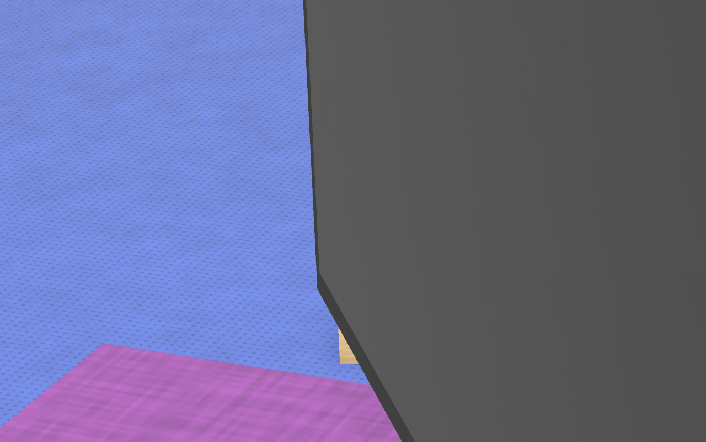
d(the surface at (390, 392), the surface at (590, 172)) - 308 mm
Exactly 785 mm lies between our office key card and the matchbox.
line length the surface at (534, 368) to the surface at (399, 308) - 181 mm
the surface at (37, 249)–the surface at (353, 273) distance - 2156 mm
